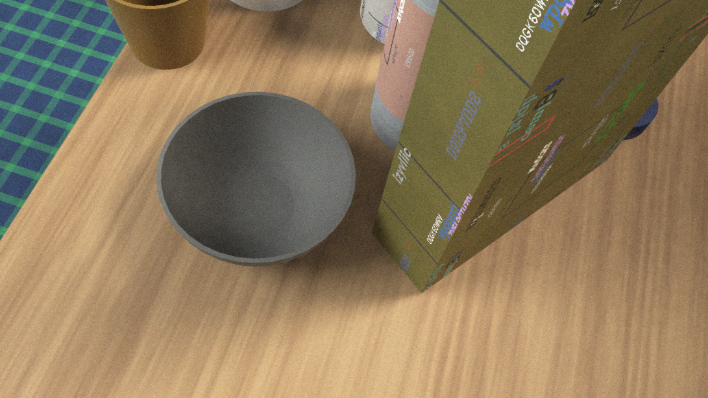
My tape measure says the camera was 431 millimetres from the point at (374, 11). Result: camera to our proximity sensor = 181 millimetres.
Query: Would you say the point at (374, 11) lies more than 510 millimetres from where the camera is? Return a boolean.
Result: False
